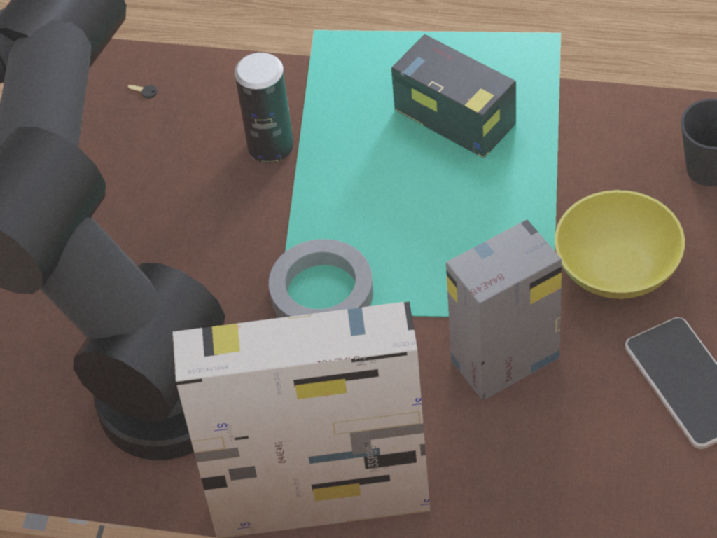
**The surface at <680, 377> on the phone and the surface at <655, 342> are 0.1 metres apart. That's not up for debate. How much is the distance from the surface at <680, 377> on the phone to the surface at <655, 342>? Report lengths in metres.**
0.1 metres

